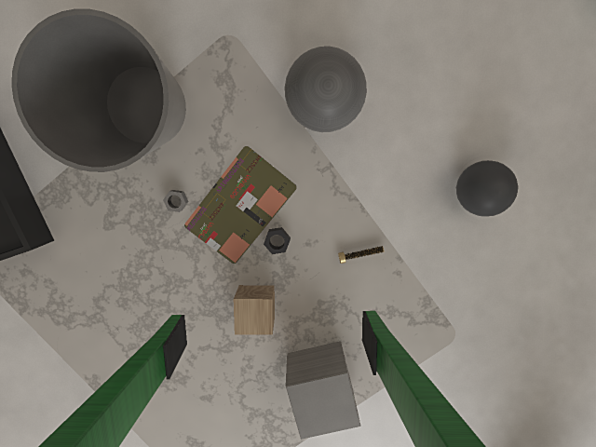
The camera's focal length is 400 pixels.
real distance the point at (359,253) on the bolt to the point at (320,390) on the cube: 112 mm
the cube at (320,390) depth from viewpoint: 307 mm
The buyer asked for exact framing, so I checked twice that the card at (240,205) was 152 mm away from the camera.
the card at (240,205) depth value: 152 mm
